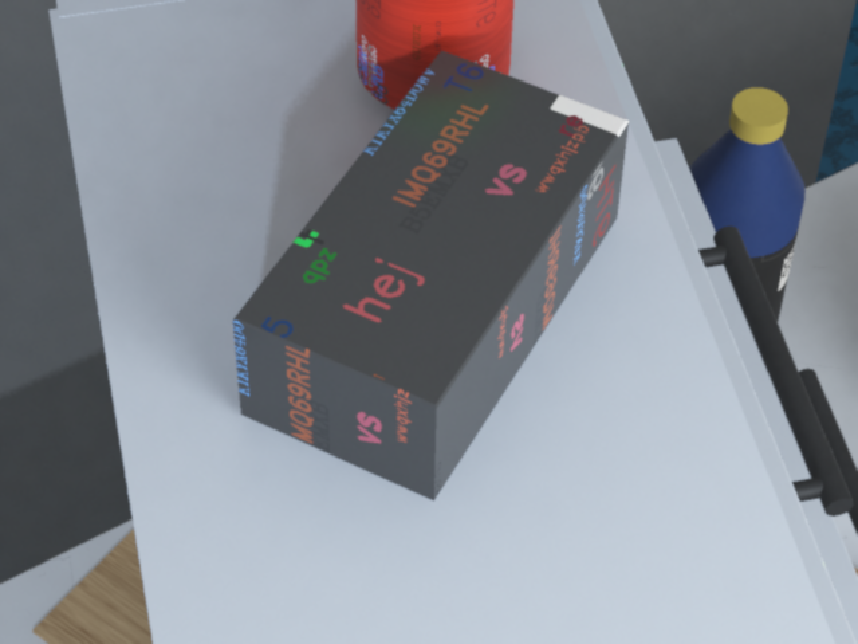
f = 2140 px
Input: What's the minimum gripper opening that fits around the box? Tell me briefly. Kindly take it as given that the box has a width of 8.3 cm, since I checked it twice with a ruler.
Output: The width of the box is 8.3 cm.
